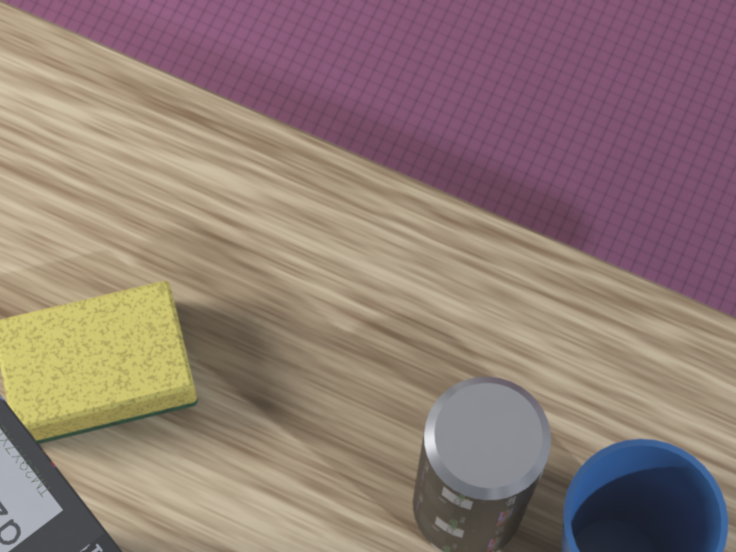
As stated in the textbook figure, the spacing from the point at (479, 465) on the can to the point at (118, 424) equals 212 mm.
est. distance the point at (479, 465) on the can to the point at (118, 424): 212 mm
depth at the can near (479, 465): 749 mm
